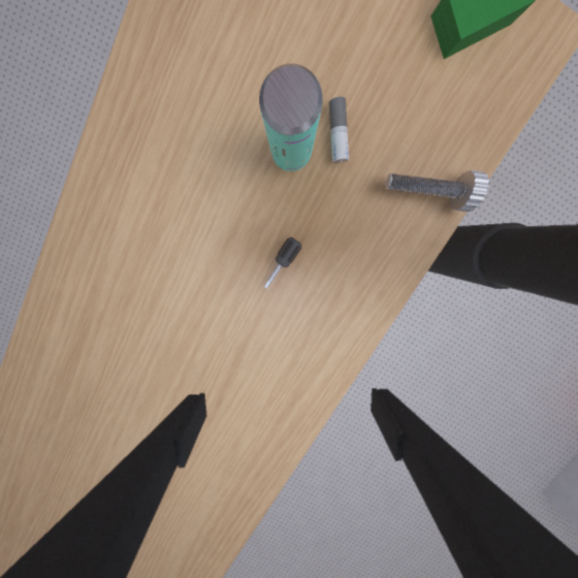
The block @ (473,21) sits 0.282 m from the camera.
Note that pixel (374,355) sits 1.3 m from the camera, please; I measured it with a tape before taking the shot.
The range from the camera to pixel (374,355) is 1.3 m.
